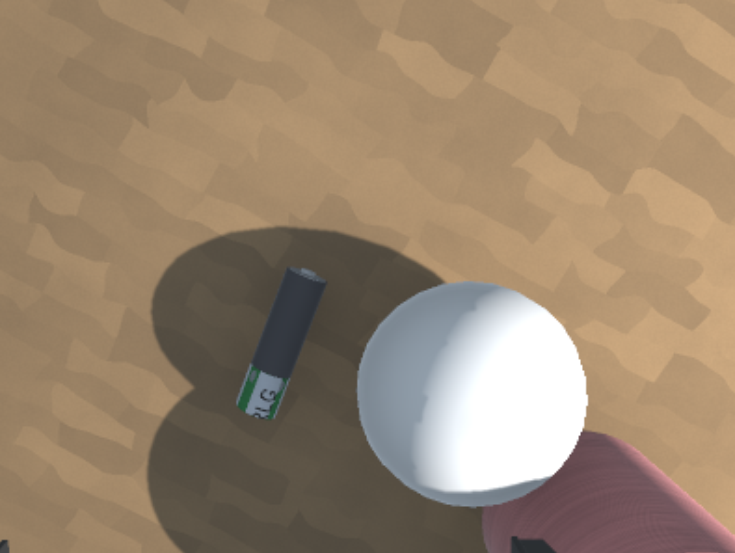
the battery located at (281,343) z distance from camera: 9.7 inches
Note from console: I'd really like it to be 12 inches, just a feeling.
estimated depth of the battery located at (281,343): 9.7 inches
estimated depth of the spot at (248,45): 9.7 inches
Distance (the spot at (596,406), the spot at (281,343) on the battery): 4.4 inches
